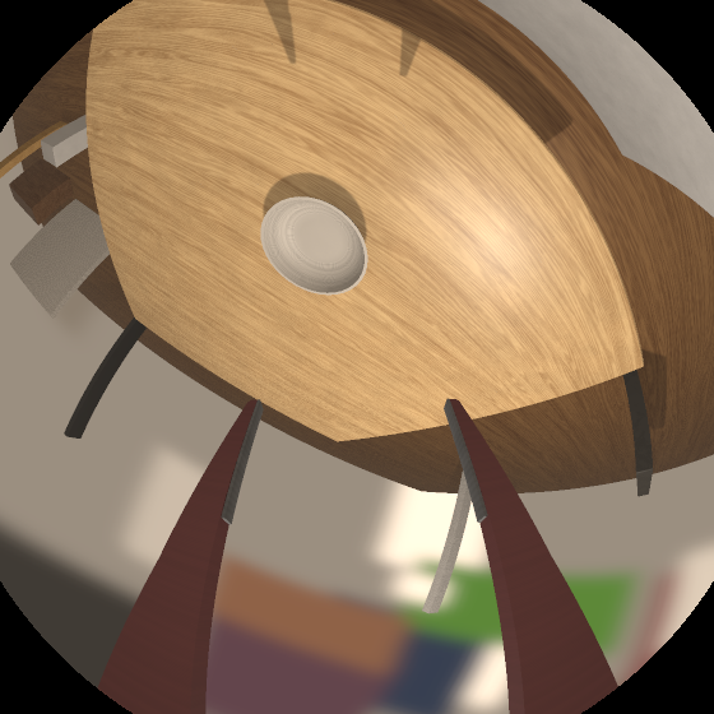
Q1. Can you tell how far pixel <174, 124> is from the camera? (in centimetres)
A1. 15.4 centimetres

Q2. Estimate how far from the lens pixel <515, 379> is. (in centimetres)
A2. 33.1 centimetres

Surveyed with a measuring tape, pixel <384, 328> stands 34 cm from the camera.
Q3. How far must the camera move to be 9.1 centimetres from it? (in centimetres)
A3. 24.9 centimetres

